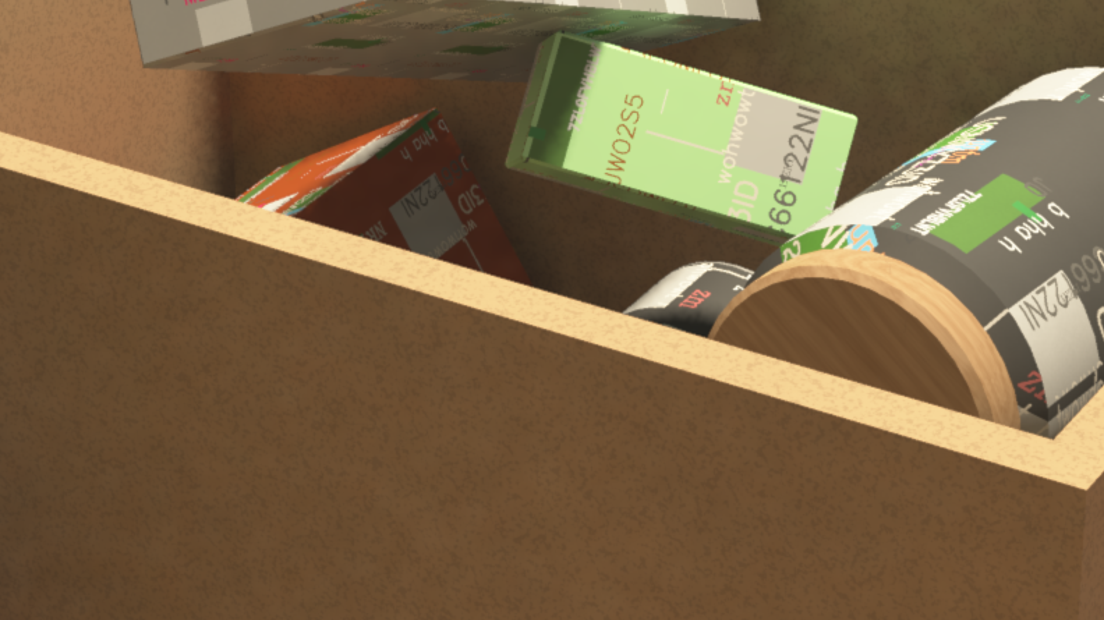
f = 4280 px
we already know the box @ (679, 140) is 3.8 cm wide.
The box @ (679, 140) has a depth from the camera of 111 cm.
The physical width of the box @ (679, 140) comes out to 3.8 cm.
